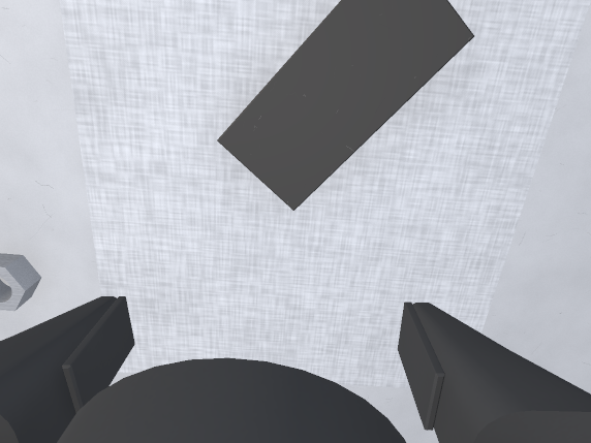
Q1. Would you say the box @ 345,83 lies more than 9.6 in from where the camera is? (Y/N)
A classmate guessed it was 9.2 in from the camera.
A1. N

